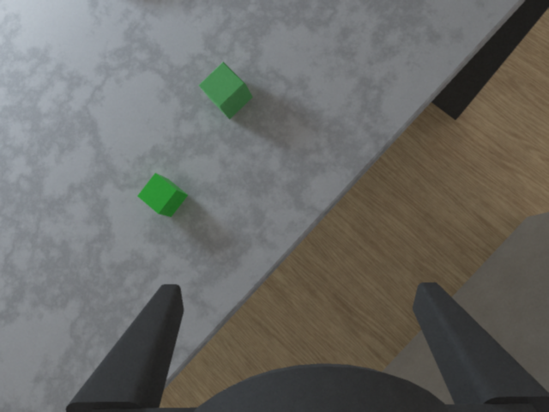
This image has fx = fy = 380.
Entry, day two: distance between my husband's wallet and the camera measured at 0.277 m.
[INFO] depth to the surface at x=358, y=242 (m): 1.182
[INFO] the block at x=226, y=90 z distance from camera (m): 0.387
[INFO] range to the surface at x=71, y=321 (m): 0.42
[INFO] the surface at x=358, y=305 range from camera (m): 1.156
